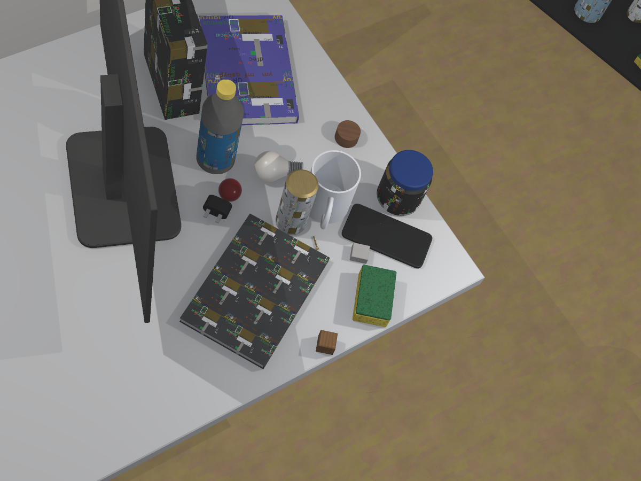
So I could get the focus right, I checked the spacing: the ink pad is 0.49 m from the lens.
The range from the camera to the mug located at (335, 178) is 1.81 m.
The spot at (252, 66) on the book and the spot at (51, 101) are 0.36 m apart.
